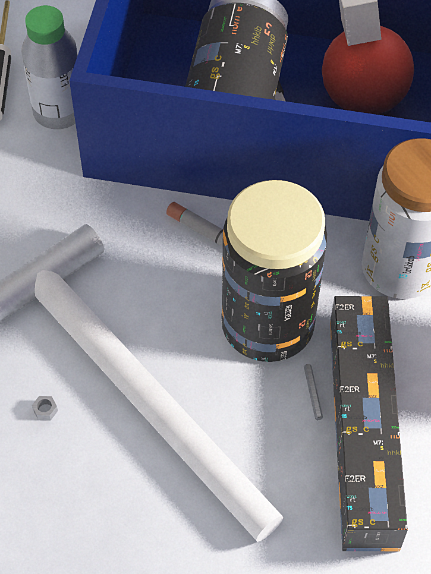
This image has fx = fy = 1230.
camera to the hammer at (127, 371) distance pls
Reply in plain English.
Somewhere near 35.5 in.
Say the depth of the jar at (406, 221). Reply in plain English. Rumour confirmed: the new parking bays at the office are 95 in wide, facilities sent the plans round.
I'd say 34.4 in.
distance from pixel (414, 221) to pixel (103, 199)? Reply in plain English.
~10.8 in
